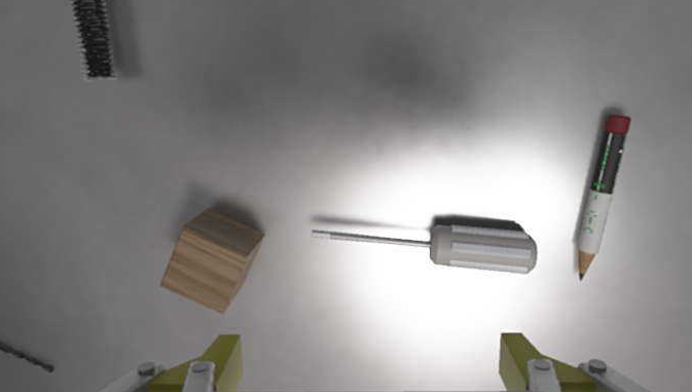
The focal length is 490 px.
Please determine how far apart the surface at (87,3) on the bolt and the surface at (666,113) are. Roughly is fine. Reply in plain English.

Approximately 29 centimeters.

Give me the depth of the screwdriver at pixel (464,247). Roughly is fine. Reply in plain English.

The screwdriver at pixel (464,247) sits about 25 centimeters away.

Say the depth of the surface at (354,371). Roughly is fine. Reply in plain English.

Roughly 30 centimeters from the viewpoint.

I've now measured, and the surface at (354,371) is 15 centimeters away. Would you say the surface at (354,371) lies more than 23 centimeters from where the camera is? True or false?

false

